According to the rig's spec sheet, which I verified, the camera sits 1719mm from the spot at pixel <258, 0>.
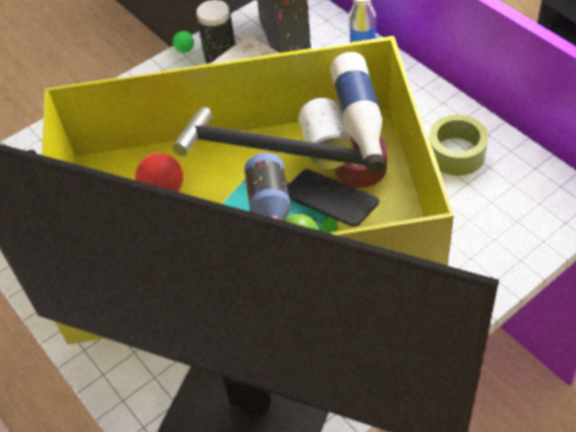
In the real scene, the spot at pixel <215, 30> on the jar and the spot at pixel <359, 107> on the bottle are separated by 405mm, point to point.
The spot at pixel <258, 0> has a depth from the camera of 1719mm.
